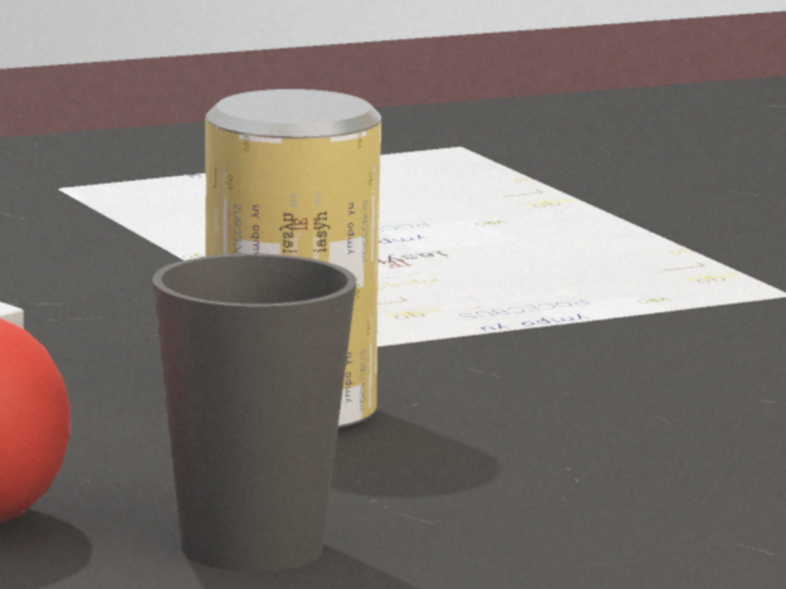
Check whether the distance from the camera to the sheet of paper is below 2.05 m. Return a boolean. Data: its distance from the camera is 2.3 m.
False
